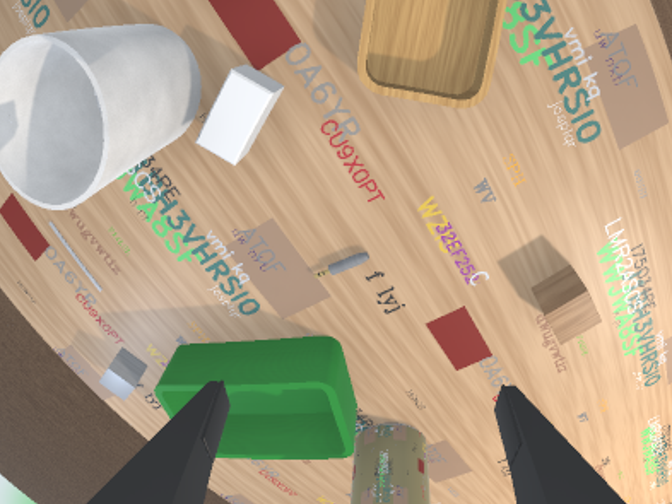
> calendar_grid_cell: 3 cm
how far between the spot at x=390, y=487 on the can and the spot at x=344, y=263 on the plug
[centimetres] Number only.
20.1
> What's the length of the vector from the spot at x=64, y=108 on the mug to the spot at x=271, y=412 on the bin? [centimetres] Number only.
32.7
